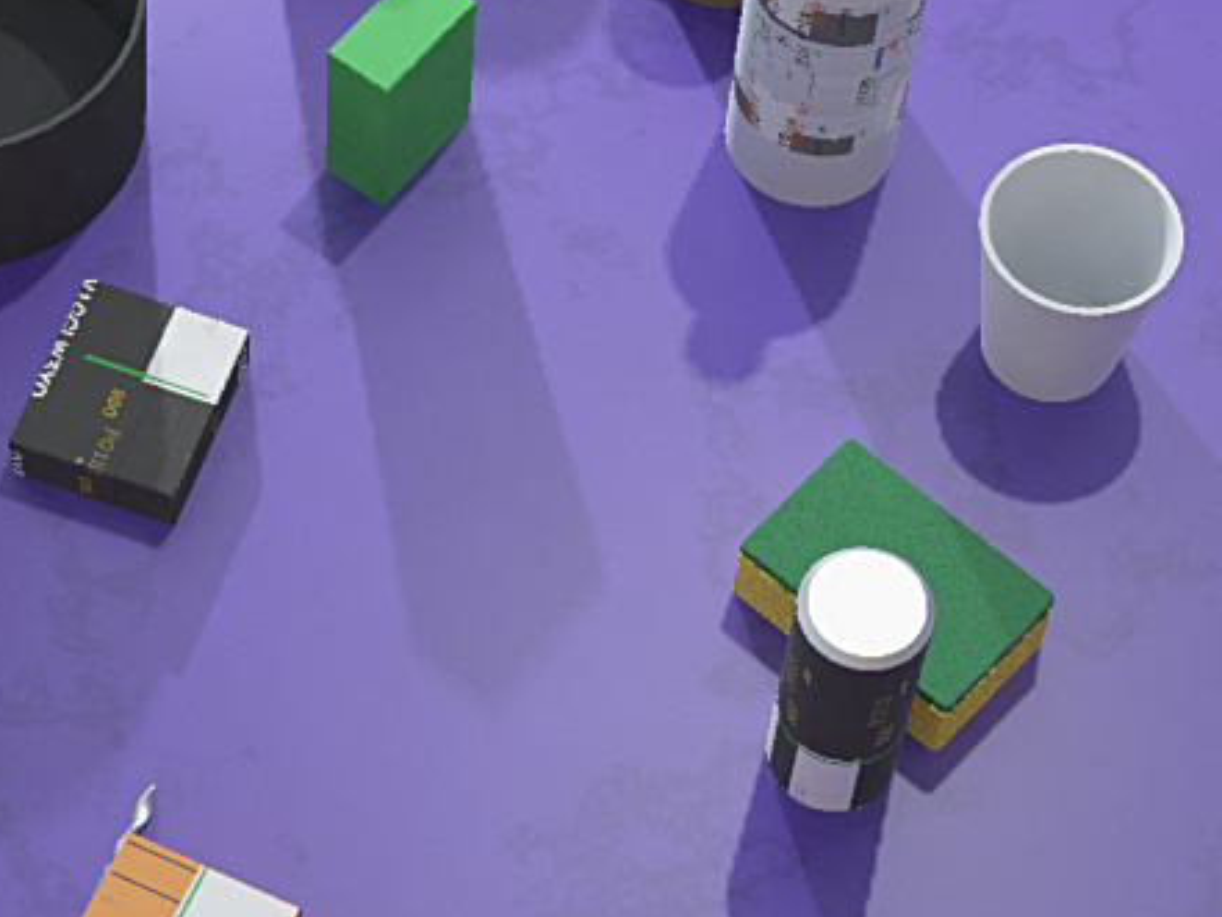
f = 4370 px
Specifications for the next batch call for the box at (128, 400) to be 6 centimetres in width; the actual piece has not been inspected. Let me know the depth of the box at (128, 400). It's about 185 centimetres away.
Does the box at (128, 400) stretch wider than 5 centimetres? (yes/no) Yes.
